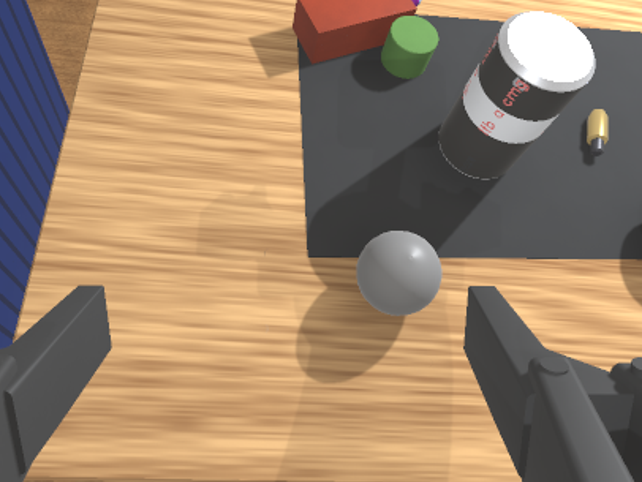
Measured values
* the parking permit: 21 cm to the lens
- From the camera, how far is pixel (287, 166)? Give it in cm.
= 43.8
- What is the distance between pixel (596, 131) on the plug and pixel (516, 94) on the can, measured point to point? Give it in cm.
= 15.8
